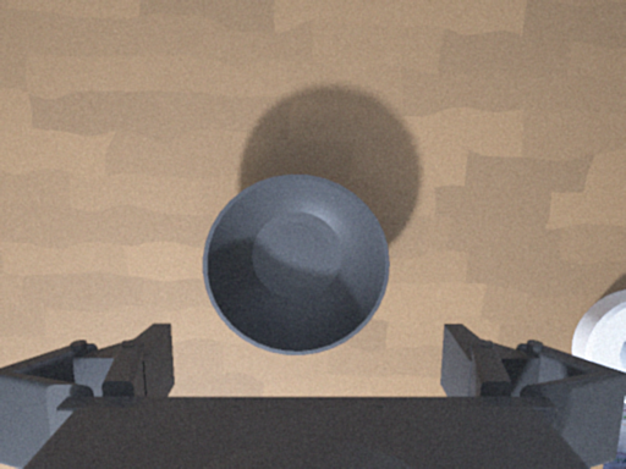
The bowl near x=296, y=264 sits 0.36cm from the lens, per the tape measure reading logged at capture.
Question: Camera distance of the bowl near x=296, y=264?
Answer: It looks closer to 34.4cm, so I'd double-check that 0.36cm.

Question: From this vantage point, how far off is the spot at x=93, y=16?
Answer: 31.1cm

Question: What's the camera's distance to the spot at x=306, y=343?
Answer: 32.5cm

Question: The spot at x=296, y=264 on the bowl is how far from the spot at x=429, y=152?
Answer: 13.1cm

